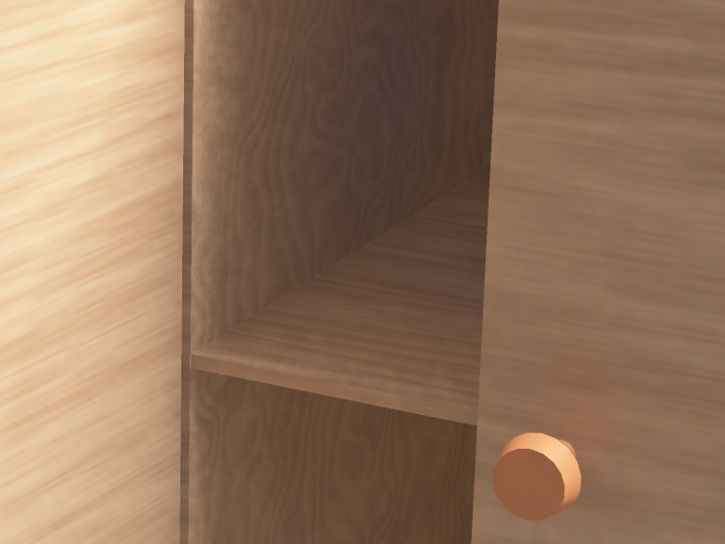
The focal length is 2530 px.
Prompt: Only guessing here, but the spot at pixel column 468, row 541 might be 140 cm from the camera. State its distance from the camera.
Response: 115.3 cm

